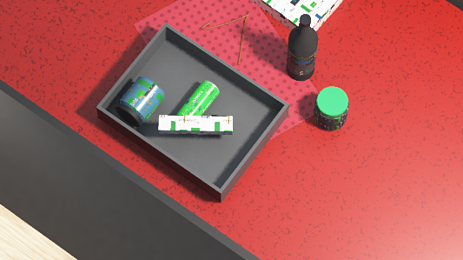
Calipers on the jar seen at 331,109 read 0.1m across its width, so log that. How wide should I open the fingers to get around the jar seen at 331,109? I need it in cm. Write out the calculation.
Actual span ≈ 10.0 cm, as given
There's nothing to calculate: the width is 10.0 cm.
